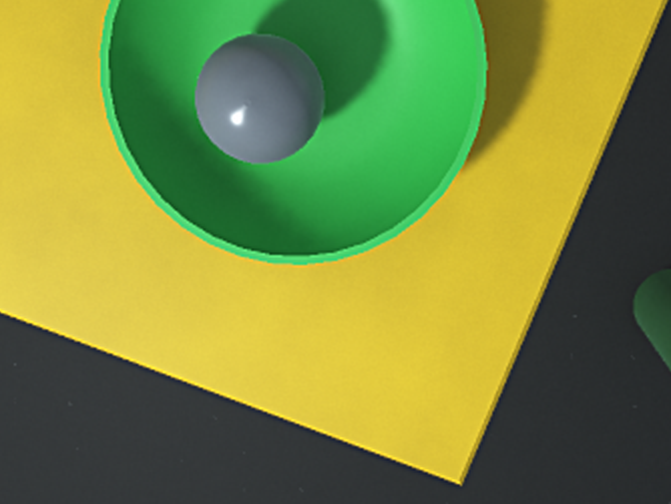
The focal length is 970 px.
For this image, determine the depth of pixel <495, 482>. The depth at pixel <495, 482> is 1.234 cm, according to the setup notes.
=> About 1.234 m, going by the photo. Is 1.234 cm a typo?
